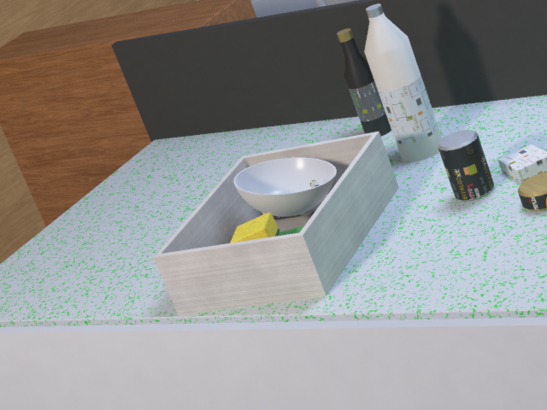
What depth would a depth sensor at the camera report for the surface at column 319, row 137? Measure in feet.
11.1 feet.
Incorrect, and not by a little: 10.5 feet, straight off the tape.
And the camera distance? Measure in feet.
10.5 feet.
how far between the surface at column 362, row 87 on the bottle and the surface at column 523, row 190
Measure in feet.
2 feet.
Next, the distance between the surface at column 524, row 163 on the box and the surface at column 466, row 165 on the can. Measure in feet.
0.4 feet.
